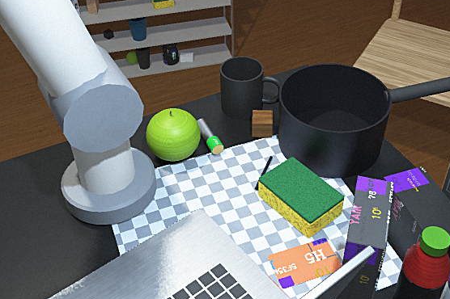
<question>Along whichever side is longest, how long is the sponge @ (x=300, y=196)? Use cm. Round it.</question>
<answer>around 11 centimeters</answer>
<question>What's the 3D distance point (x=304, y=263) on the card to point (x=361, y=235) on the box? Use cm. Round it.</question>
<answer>around 21 centimeters</answer>
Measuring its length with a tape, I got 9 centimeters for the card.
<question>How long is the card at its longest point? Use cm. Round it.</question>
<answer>9 centimeters</answer>
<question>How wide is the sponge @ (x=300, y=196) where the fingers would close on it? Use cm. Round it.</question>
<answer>around 8 centimeters</answer>
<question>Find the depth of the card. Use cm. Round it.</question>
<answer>around 79 centimeters</answer>
